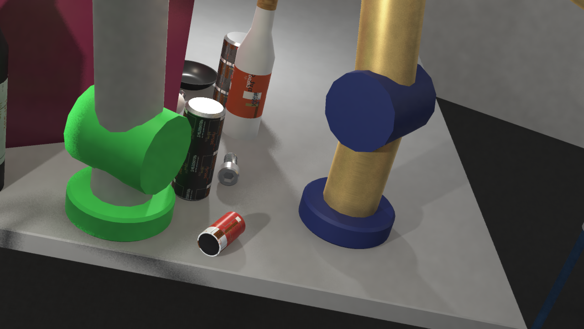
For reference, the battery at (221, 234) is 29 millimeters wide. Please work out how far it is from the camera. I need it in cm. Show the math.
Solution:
Real size = 2.9 cm (your figure)
Edges: (213, 223), (229, 244)
Size in the image = √((229 - 213)² + (244 - 223)²) = 26 px
Focal length ≈ 710 px
Depth = focal length × real size / size in the image = 710 × 2.9 / 26 = 79.2 cm
